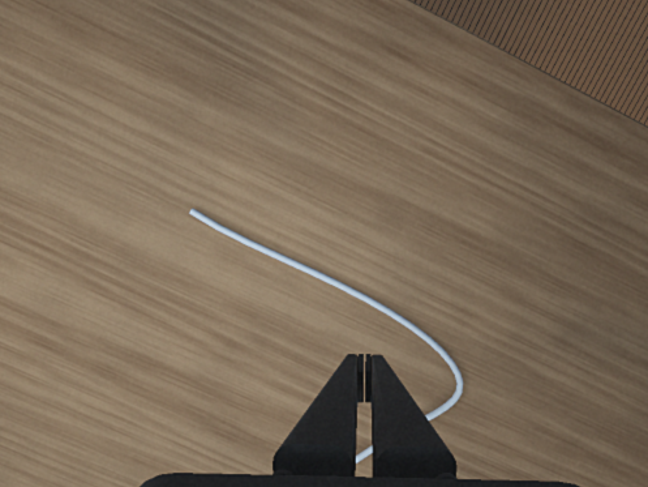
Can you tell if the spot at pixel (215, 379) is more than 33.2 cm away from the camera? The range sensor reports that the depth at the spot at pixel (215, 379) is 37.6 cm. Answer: Yes
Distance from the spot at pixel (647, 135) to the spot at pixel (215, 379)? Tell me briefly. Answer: I get 45.1 cm.
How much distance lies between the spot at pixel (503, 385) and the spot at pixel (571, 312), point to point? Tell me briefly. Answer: 9.4 cm
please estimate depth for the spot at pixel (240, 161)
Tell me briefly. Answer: 35.5 cm.
